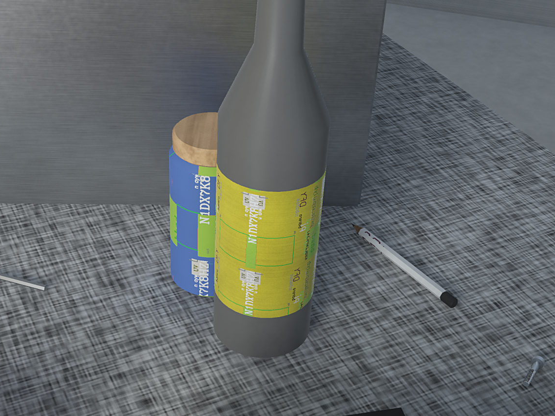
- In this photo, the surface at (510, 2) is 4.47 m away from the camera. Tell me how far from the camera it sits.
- 4.47 m
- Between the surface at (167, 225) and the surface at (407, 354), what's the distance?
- 0.33 m
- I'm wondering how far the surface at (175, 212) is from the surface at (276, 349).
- 0.17 m
